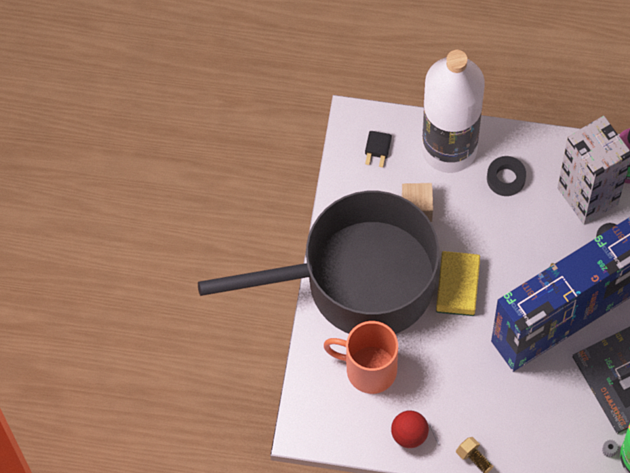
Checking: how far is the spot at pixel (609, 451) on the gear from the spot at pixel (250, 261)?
Measured in 3D, the distance from the spot at pixel (609, 451) on the gear to the spot at pixel (250, 261) is 123cm.
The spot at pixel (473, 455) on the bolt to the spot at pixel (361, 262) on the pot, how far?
Measured point to point, the spot at pixel (473, 455) on the bolt and the spot at pixel (361, 262) on the pot are 36cm apart.
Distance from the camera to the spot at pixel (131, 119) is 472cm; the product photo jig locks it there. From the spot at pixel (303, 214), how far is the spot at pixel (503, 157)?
A string stretched from the spot at pixel (303, 214) to the spot at pixel (503, 157) would measure 101cm.
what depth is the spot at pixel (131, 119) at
Along the camera's viewing axis, the spot at pixel (131, 119) is 472cm out.
